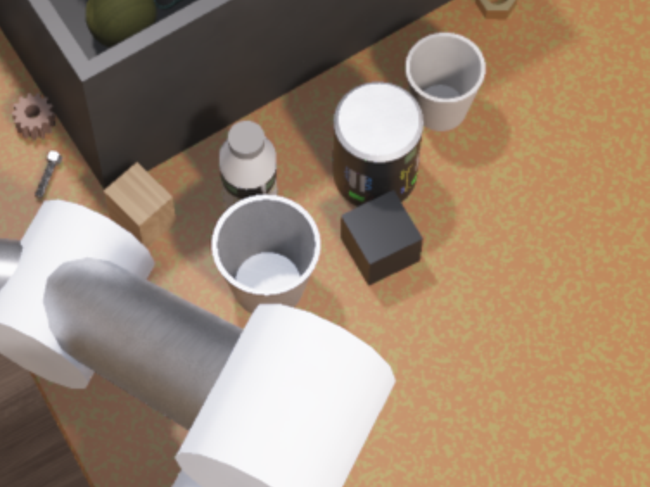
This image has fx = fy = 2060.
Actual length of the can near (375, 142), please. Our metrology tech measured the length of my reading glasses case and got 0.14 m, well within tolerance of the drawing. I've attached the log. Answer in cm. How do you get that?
Distance from the camera ≈ 174.5 cm
Edges: (376, 198), (379, 84)
Span in pixels = √((379 − 376)² + (198 − 84)²) = 114 px
Actual span = distance from the camera × span in pixels ÷ focal length = 174.5 × 114 ÷ 2060 = 9.7 cm
